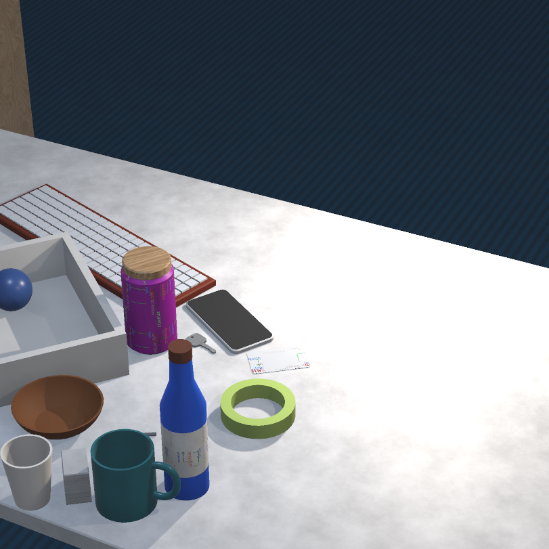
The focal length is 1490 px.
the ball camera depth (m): 2.29
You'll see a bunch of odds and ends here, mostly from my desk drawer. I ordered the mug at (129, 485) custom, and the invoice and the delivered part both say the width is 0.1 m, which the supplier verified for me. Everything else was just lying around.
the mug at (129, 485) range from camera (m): 1.95
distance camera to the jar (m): 2.22
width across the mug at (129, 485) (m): 0.1
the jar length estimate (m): 0.17
